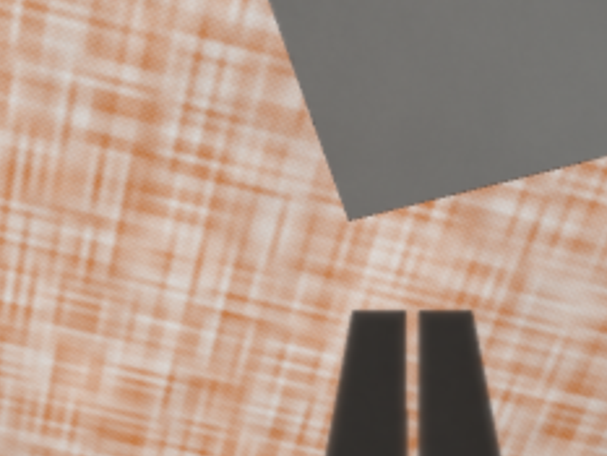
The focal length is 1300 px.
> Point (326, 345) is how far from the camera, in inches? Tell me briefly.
In camera coordinates, point (326, 345) has a depth of 14.6 inches.
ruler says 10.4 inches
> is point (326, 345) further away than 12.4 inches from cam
No.
